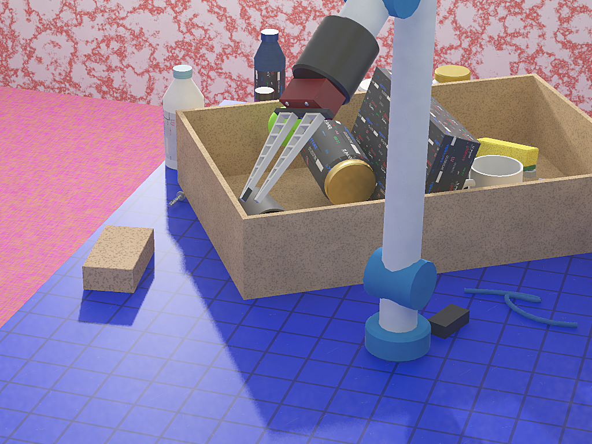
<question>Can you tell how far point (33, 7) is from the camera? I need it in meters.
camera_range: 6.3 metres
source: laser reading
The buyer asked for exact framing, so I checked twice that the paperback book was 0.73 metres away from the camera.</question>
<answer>6.3 metres</answer>
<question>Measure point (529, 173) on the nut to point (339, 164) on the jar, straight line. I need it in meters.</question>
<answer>0.46 metres</answer>
